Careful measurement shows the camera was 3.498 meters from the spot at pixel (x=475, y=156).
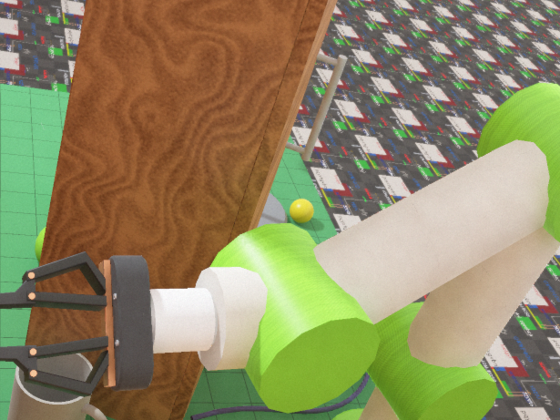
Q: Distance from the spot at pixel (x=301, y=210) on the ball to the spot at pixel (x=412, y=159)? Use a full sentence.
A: The direct distance between the spot at pixel (x=301, y=210) on the ball and the spot at pixel (x=412, y=159) works out to 1.999 meters.
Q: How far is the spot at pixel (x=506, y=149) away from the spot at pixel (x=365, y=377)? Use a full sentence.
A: The straight-line distance between the spot at pixel (x=506, y=149) and the spot at pixel (x=365, y=377) is 0.481 meters.
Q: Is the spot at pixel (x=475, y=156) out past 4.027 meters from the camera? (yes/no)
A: No
